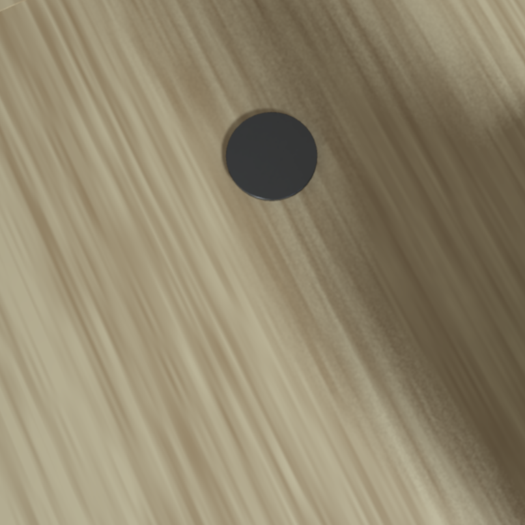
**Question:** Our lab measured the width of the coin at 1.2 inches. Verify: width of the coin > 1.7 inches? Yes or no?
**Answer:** no

